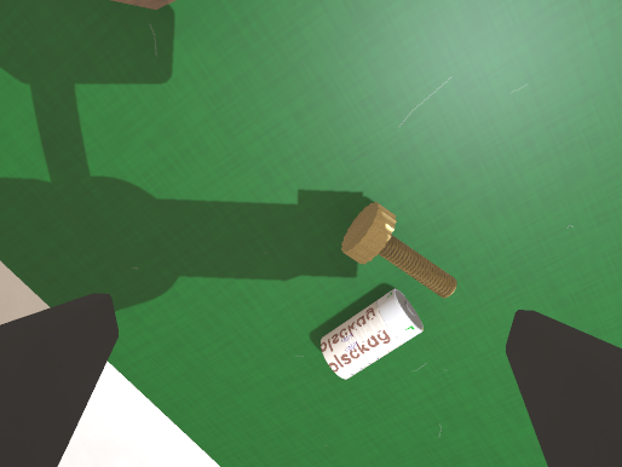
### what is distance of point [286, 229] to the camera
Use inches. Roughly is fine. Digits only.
9

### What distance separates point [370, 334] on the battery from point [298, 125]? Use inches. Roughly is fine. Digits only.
4

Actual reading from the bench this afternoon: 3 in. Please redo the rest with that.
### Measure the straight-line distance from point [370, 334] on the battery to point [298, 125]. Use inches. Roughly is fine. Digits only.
3

